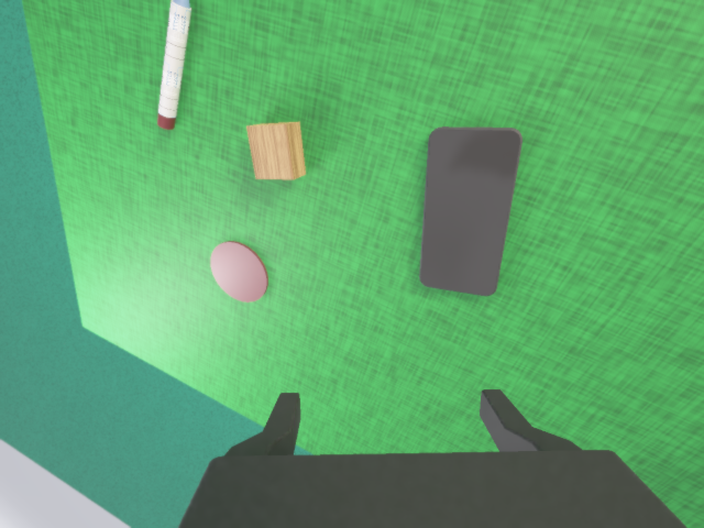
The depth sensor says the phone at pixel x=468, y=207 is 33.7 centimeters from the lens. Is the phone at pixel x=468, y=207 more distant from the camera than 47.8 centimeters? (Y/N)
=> N.
